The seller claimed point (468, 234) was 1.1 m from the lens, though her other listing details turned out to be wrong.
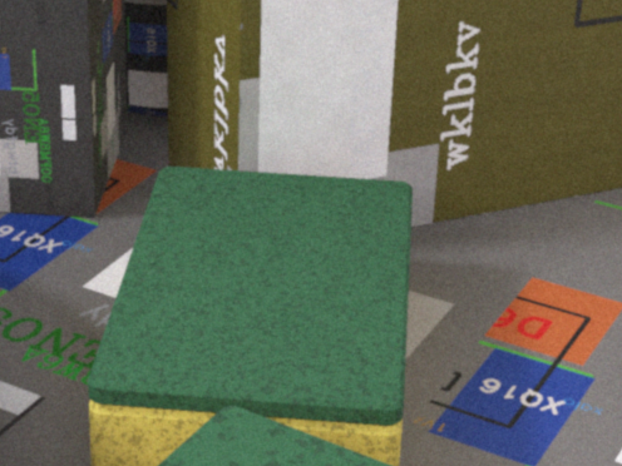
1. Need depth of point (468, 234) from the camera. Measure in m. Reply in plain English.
The depth of point (468, 234) is 0.497 m.
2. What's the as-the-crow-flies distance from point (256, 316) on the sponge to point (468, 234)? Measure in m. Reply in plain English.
The segment joining point (256, 316) on the sponge and point (468, 234) has a length of 0.122 m.
